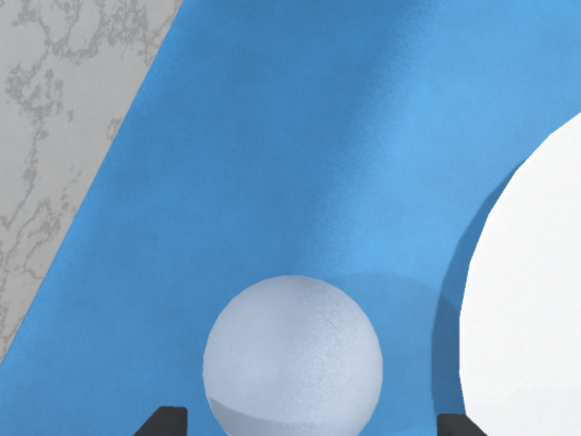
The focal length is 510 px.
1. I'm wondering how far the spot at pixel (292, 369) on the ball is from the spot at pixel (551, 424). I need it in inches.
4.5
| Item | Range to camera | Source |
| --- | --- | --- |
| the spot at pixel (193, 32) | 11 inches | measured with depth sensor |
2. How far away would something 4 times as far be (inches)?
44
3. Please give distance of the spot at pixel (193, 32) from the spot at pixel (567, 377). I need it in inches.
9.9
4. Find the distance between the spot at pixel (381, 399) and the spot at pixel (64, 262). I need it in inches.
6.7
